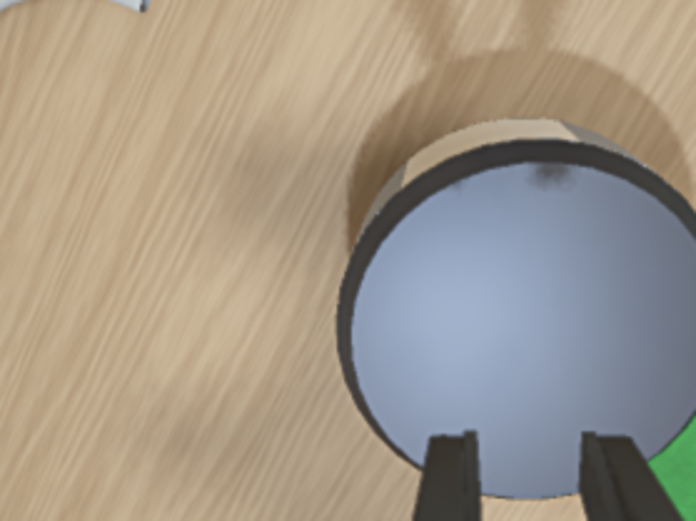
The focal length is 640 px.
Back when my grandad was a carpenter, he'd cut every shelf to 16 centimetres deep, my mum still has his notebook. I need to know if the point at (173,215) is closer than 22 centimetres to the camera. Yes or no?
yes

